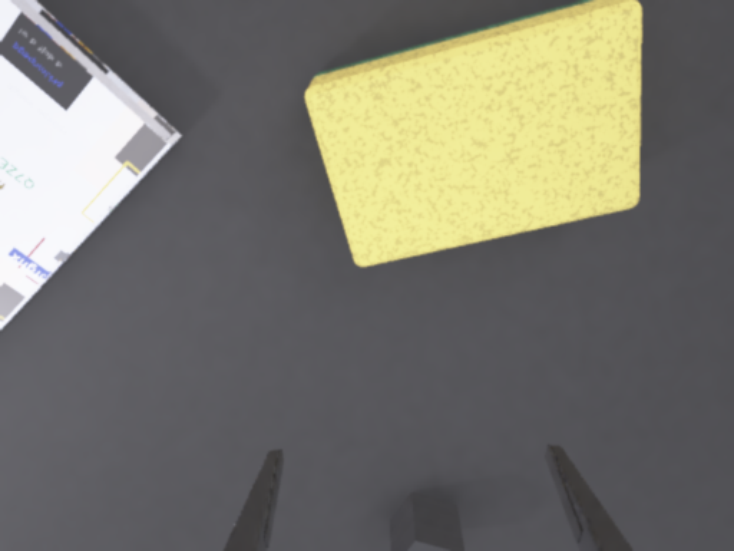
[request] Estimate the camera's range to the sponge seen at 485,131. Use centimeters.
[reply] Estimated at 15.7 centimeters.
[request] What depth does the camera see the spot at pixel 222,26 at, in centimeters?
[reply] The camera is 16.7 centimeters from the spot at pixel 222,26.
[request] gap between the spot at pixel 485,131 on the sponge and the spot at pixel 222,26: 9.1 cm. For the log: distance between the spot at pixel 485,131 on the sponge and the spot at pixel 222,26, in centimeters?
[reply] It's 9.1 centimeters, as stated.
